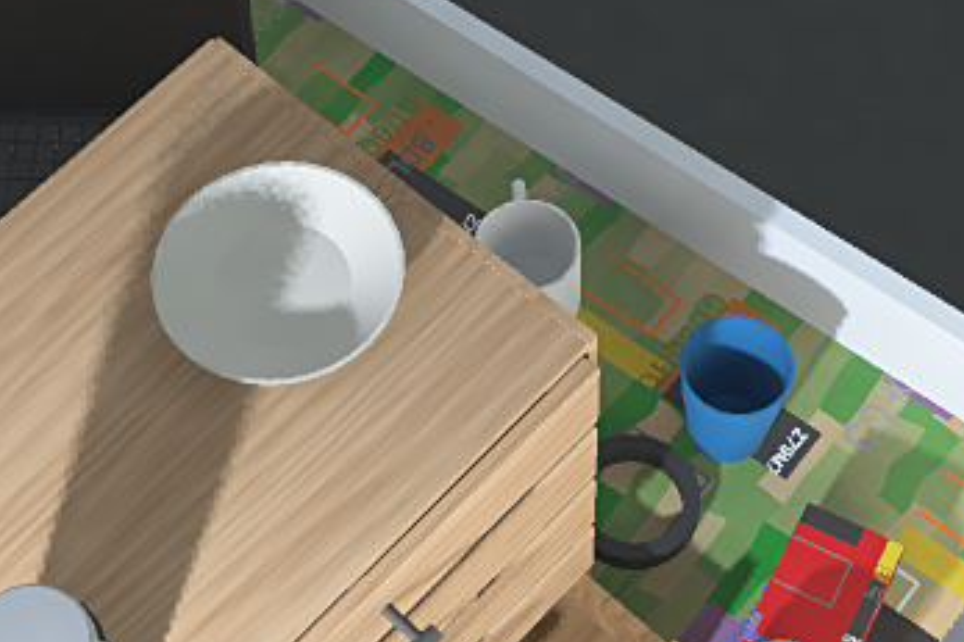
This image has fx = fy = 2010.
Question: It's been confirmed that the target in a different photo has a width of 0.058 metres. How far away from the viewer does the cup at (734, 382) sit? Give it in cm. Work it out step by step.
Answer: True size: about 8.3 cm
Edges: (682, 387), (790, 387)
Apparent size = 790 - 682 = 108 px
Distance from the camera = focal length * true size / apparent size = 2010 * 8.3 / 108 = 154.5 cm
